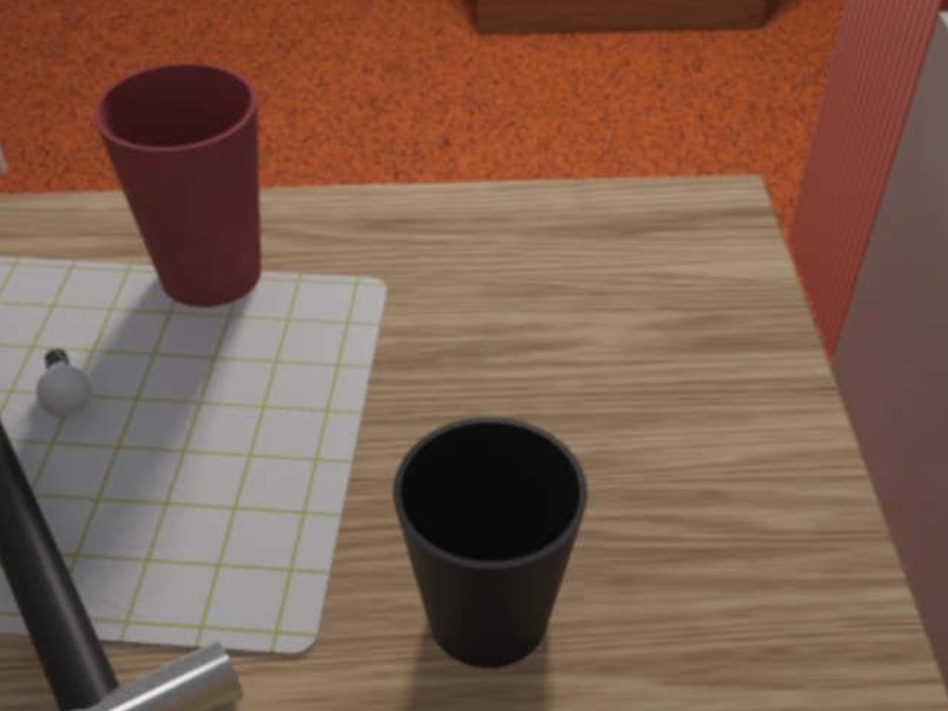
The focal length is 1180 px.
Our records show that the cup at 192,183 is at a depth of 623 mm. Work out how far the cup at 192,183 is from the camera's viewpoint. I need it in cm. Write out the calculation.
Distance ≈ 62.3 cm (as stated)
So the depth is 62.3 cm.
